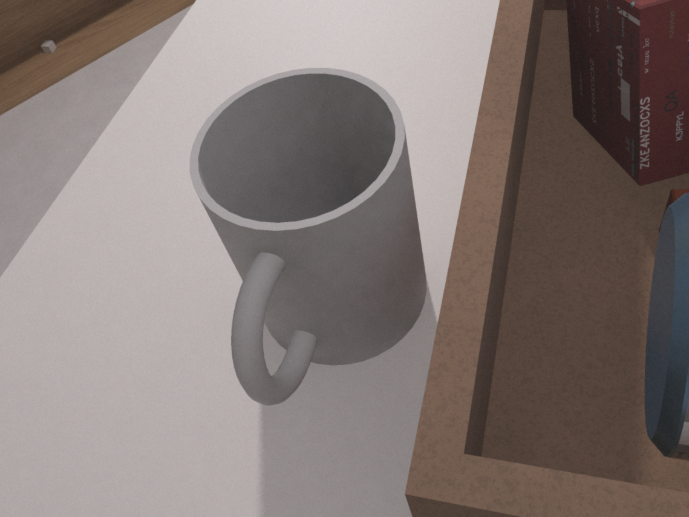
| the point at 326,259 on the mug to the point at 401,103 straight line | 0.164 m |
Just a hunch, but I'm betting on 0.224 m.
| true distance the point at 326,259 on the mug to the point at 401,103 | 0.164 m |
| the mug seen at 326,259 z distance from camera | 0.231 m |
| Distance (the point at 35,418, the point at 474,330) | 0.197 m |
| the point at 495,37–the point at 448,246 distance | 0.089 m |
